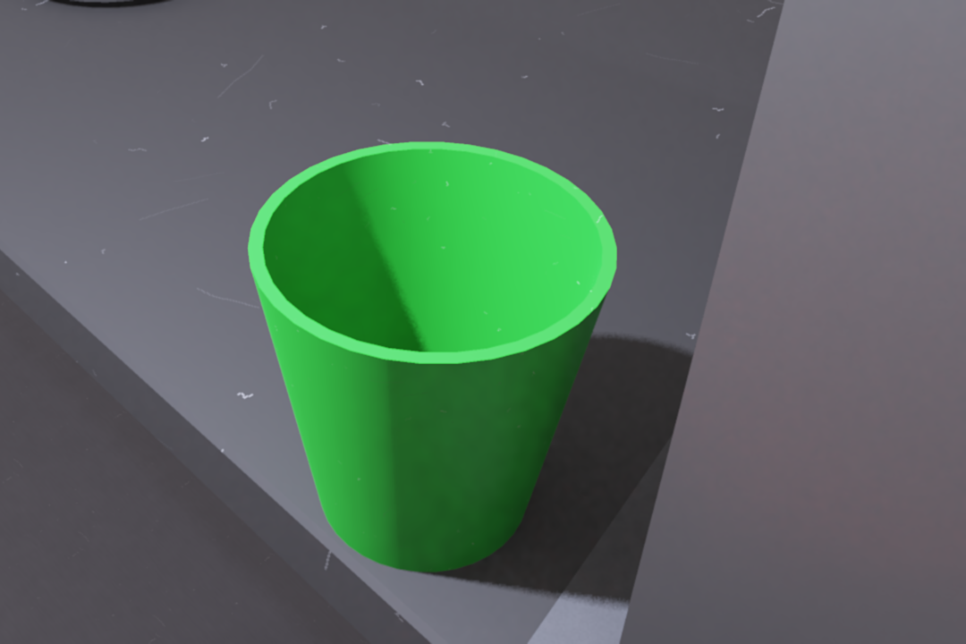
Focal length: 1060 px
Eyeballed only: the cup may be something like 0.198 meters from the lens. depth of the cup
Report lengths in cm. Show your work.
Real span ≈ 10.2 cm
Edge pixels: (330, 524), (472, 146)
Span in the image = √((472 - 330)² + (524 - 146)²) = 404 px
Distance from the camera = focal length · real span / span in the image = 1060 · 10.2 / 404 = 26.8 cm
